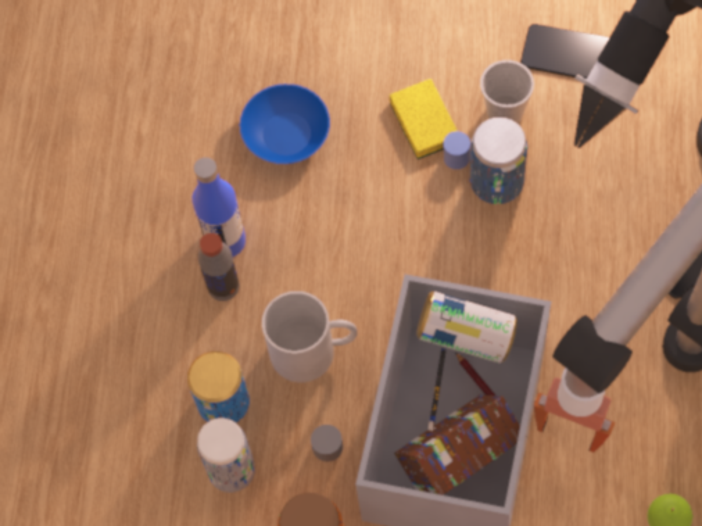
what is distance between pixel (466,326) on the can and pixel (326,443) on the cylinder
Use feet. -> 0.9
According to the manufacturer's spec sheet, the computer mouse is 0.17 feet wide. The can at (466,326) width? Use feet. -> 0.2
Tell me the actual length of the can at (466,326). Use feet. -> 0.4
